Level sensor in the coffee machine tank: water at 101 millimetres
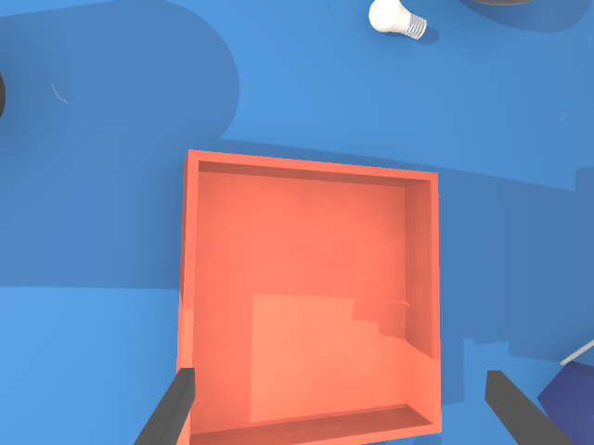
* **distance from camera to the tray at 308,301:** 258 millimetres
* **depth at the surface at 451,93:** 310 millimetres
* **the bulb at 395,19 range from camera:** 274 millimetres
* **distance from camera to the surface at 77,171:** 222 millimetres
